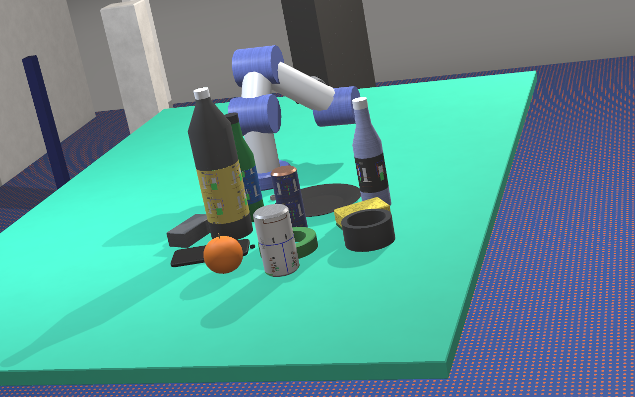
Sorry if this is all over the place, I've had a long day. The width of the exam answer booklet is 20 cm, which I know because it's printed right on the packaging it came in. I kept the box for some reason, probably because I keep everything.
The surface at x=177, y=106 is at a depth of 714 cm.
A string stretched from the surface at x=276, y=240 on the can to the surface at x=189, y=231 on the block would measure 31 cm.
